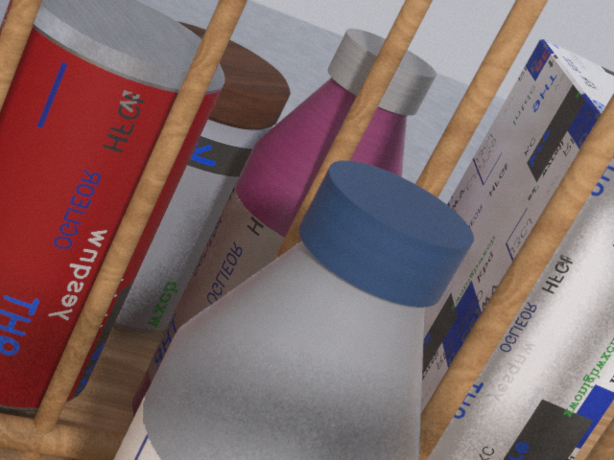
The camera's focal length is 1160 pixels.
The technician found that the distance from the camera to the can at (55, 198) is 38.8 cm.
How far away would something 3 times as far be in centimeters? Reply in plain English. Going by the figure you gave, it's 116.4 cm.
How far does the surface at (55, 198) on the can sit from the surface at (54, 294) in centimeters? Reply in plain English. 3.7 cm
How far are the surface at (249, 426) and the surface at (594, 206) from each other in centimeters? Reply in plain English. Straight line: 13.4 cm.
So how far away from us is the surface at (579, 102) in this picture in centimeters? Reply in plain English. The depth is 36 cm.
